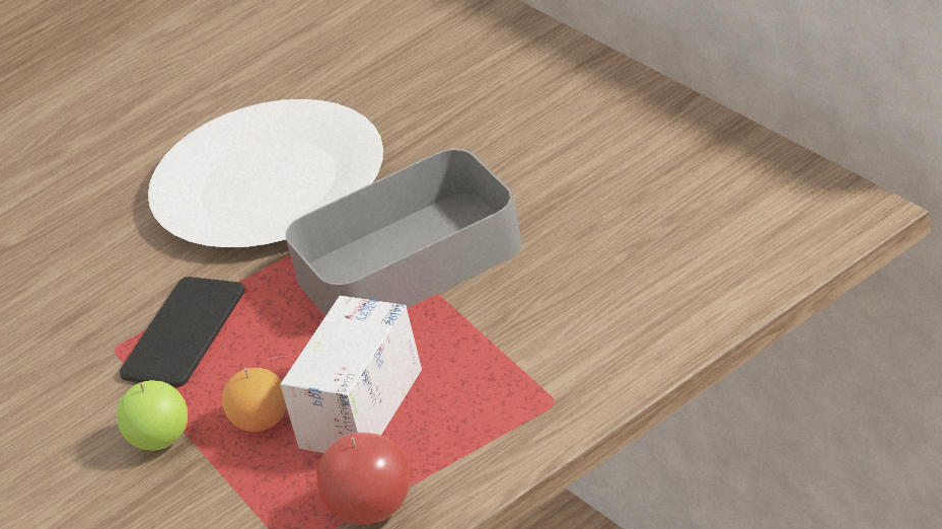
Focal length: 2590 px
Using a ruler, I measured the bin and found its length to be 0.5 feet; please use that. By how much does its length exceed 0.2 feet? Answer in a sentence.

Going by the figure you gave, it's 0.3 feet.

